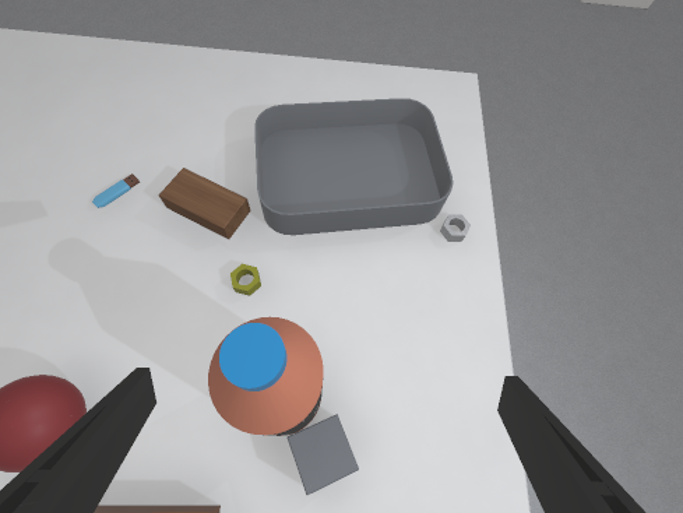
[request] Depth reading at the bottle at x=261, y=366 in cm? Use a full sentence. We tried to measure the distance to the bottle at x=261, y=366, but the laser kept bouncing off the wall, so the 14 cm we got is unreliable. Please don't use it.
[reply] Along the camera's viewing axis, the bottle at x=261, y=366 is 17.1 centimetres out.
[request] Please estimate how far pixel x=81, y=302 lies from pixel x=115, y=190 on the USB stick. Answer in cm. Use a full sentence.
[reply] Pixel x=115, y=190 on the USB stick and pixel x=81, y=302 are 12.2 centimetres apart.
